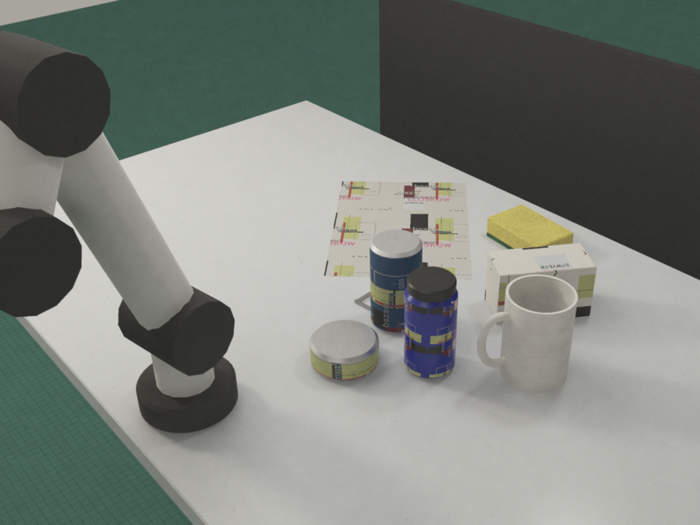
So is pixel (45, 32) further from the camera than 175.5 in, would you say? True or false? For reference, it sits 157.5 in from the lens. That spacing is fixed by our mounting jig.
false
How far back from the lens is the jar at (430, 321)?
31.9 in
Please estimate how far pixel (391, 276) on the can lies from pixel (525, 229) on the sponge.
9.5 in
